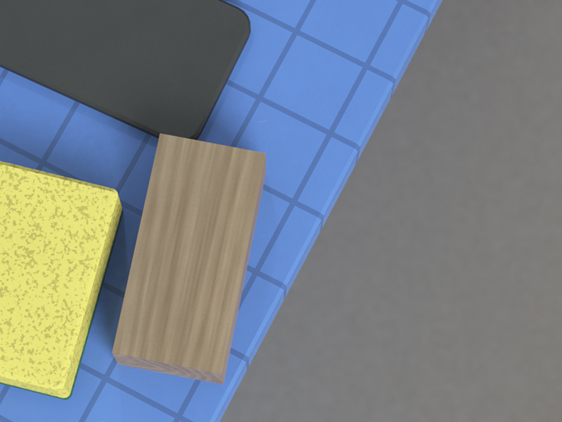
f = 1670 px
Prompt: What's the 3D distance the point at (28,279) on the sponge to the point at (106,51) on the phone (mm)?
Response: Roughly 126 mm in a straight line.

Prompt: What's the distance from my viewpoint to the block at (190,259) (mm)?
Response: Roughly 770 mm.

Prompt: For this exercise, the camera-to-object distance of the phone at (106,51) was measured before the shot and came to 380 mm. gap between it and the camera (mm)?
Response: You said it's 380 mm.

